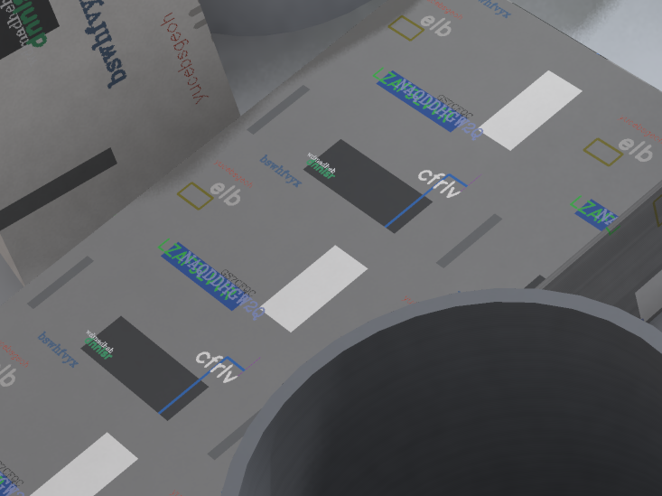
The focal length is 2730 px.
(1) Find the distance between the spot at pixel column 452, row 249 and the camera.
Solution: 571 mm
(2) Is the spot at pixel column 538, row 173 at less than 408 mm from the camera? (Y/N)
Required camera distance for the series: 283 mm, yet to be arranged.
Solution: N
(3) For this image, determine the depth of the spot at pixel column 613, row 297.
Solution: 578 mm
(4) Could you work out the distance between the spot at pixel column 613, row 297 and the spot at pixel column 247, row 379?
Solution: 81 mm
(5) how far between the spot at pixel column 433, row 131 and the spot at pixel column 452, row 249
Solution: 35 mm
